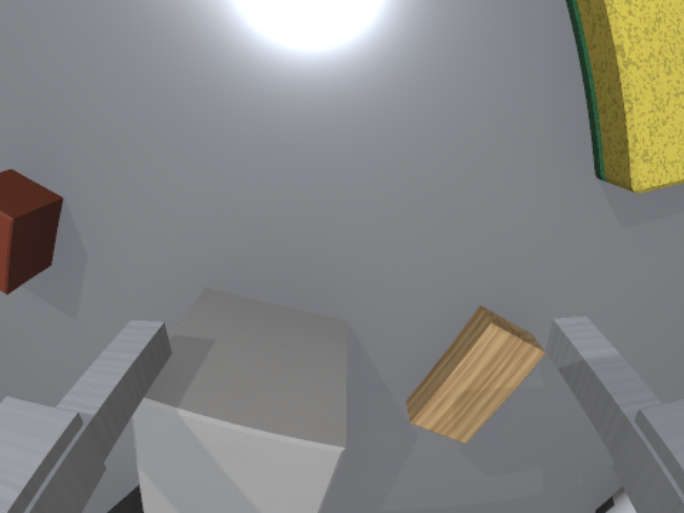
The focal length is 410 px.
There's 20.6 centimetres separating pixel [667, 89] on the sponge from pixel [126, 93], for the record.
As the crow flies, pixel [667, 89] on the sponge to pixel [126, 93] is 20.6 centimetres.
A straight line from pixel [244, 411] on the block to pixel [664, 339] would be 21.8 centimetres long.
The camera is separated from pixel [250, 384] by 12 centimetres.
